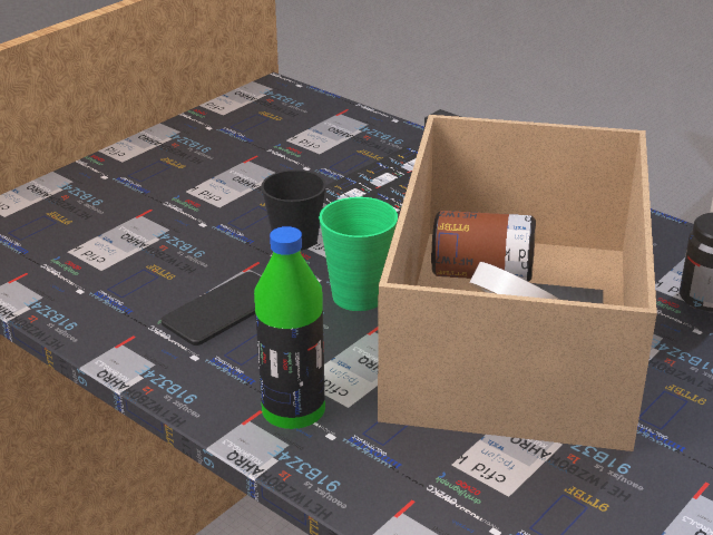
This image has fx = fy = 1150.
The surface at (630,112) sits 3.82 m from the camera.
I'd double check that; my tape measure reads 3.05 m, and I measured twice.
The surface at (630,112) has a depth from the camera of 3.05 m.
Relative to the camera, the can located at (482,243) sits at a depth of 1 m.
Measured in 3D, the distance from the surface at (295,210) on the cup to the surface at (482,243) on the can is 0.23 m.
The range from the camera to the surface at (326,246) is 1.06 m.
